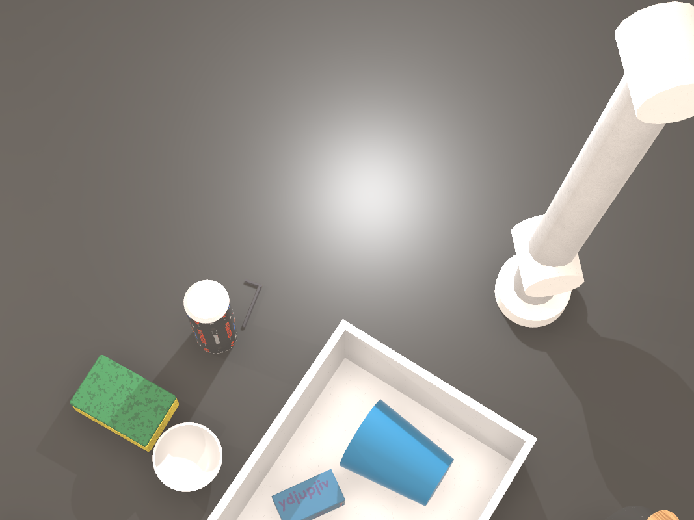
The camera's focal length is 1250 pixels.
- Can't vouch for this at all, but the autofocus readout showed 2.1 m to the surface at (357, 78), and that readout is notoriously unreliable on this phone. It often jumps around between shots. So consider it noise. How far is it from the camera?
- Around 1.7 m.
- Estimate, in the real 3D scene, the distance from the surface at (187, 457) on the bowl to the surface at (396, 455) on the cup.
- That's roughly 0.26 m.
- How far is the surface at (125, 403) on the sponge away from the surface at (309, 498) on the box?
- Looks like 0.25 m.
